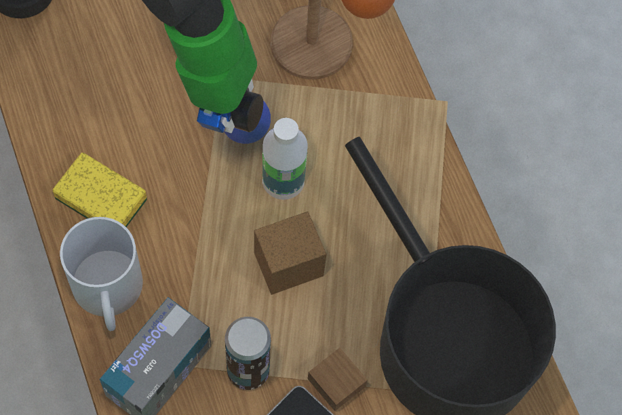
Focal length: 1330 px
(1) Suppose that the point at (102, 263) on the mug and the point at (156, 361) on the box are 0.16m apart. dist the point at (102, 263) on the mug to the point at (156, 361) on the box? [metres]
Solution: 0.16m
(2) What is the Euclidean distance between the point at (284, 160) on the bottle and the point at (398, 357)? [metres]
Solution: About 0.24m
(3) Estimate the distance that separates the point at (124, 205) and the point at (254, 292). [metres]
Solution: About 0.17m
